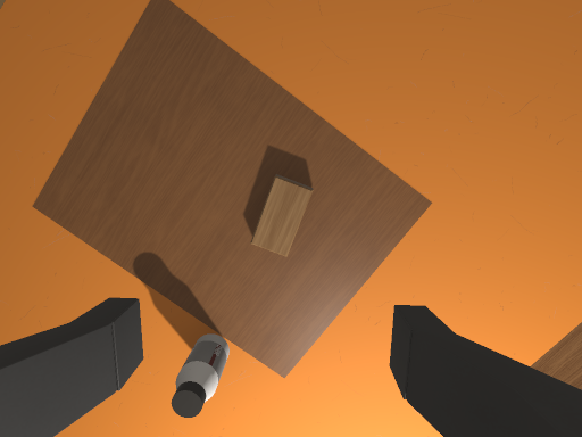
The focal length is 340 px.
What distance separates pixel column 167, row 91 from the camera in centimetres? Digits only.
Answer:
35.5
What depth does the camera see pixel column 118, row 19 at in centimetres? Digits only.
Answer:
34.3
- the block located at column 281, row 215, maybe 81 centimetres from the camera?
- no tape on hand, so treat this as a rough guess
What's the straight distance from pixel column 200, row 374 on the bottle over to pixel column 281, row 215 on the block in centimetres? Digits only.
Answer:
18
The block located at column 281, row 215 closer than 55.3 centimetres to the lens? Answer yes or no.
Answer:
yes
